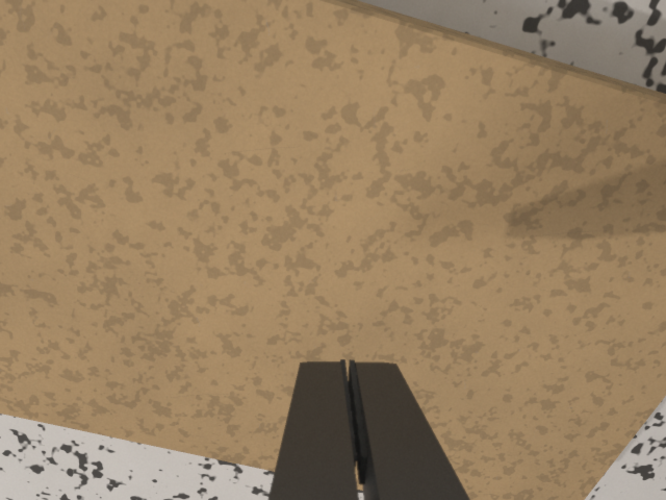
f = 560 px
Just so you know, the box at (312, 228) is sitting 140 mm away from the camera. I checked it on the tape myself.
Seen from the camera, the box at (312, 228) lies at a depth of 140 mm.
